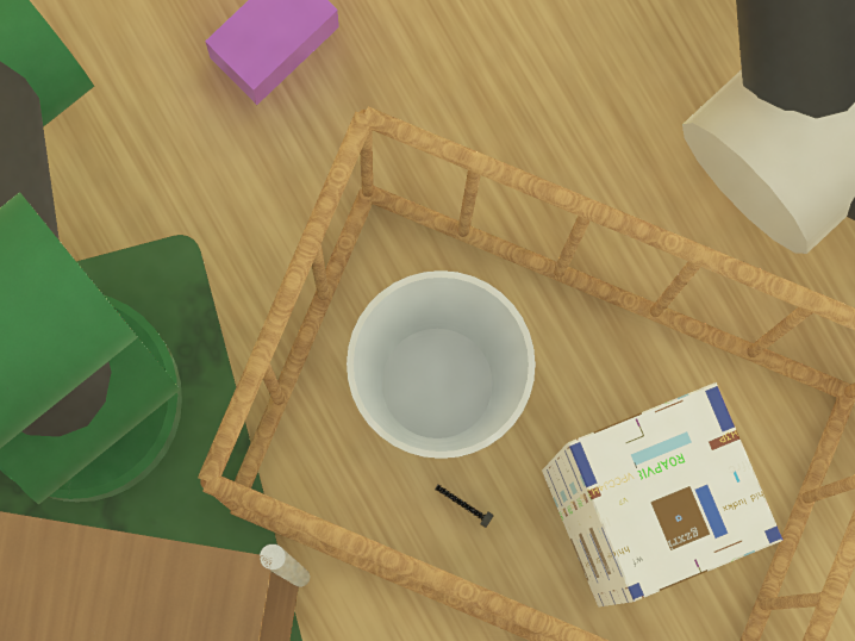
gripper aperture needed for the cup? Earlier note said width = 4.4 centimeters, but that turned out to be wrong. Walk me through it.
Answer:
Distance from the camera ≈ 119.1 cm
Endpoints: (374, 298), (507, 430)
Size in pixels = √((507 - 374)² + (430 - 298)²) = 187 px
Focal length ≈ 2620 px
Real size = distance from the camera · size in pixels / focal length = 119.1 · 187 / 2620 = 8.5 cm
